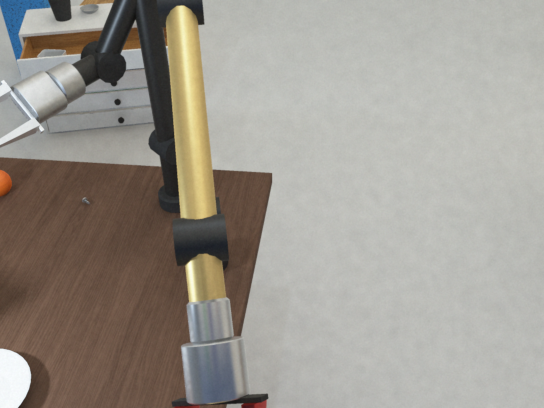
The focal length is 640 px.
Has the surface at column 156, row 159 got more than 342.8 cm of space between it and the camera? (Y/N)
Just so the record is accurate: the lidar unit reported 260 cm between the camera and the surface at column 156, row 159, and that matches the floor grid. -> N.
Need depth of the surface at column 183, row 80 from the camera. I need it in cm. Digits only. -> 78.5
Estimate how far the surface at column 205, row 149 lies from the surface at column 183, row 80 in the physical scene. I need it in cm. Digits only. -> 9.7
